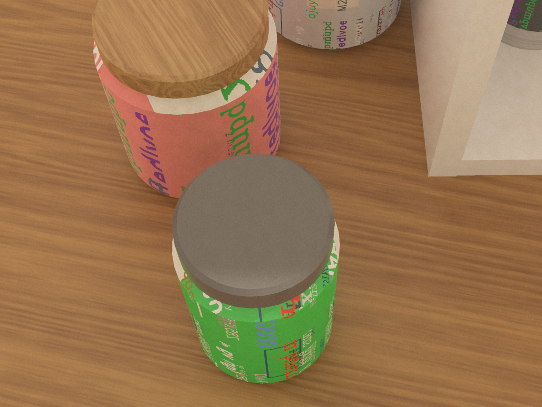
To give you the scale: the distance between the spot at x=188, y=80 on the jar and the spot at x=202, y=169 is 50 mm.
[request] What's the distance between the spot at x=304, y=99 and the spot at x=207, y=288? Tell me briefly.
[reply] 150 mm
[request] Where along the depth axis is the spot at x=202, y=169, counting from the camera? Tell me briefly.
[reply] That's 294 mm.
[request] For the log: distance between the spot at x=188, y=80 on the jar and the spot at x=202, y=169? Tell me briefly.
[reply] 50 mm, as you mentioned.
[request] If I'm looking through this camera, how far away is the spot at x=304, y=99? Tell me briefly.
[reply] Depth: 344 mm.
